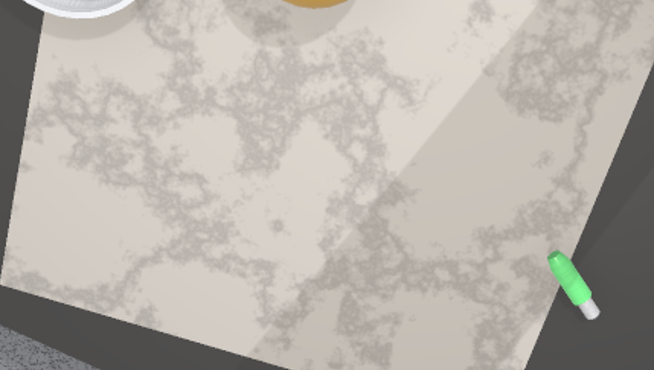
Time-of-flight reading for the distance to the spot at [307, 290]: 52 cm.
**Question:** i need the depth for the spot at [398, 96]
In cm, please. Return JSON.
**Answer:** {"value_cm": 47}

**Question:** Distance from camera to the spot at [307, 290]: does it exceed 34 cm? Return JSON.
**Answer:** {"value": true}

